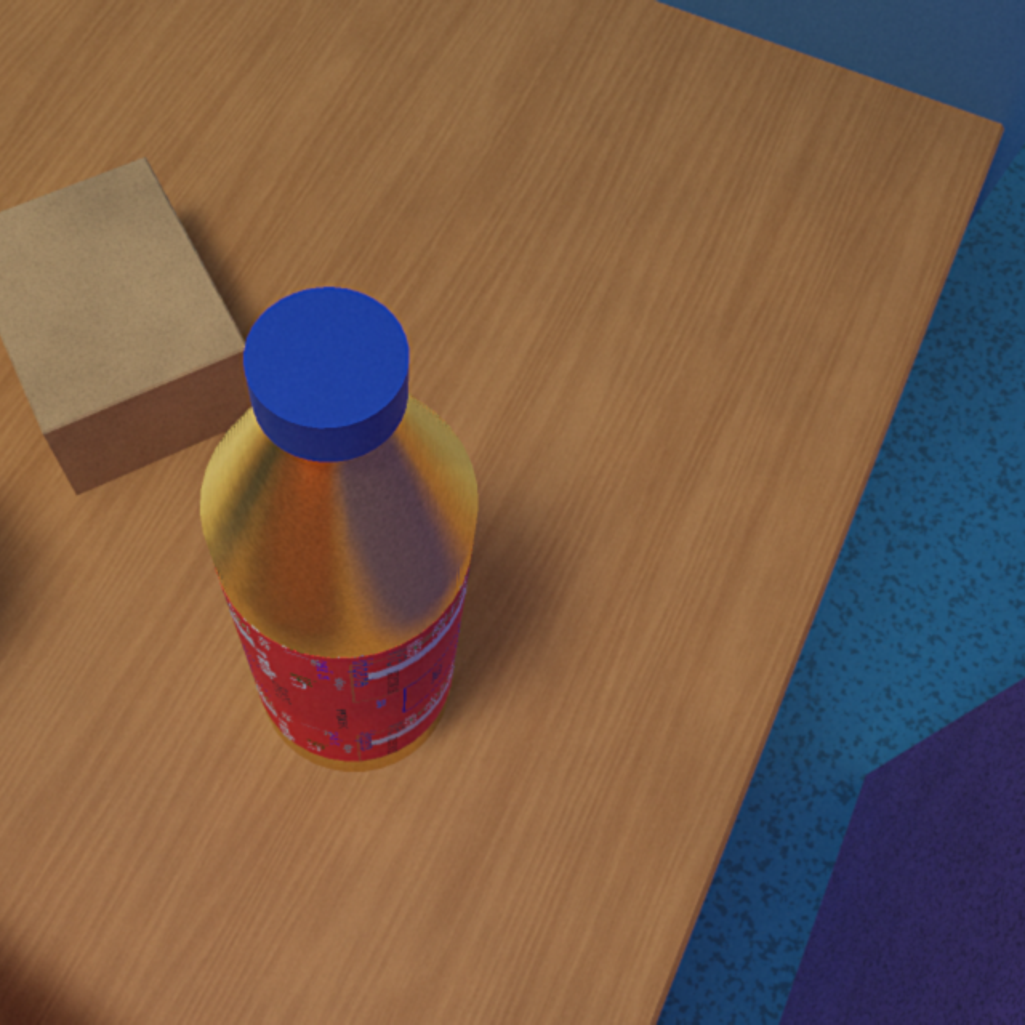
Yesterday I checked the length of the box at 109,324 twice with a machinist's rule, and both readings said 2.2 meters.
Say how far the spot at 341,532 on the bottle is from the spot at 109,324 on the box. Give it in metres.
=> 0.191 meters
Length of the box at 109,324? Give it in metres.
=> That 2.2 meters doesn't fit this picture. I'd estimate 0.1 meters.
